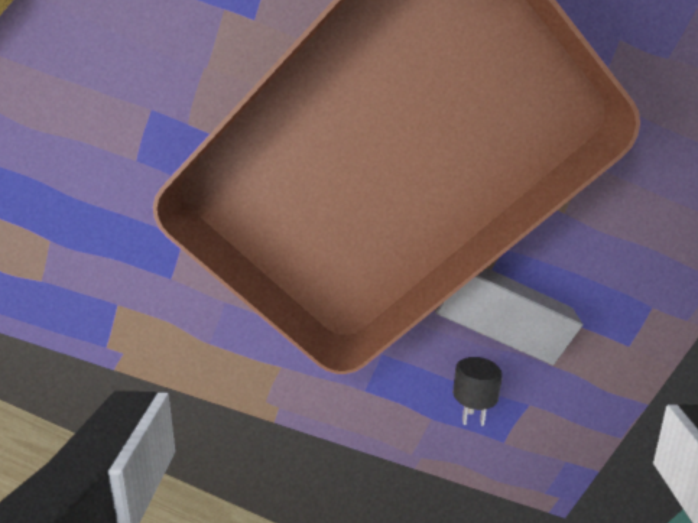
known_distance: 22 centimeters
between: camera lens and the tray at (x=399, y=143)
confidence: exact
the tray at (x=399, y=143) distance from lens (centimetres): 22
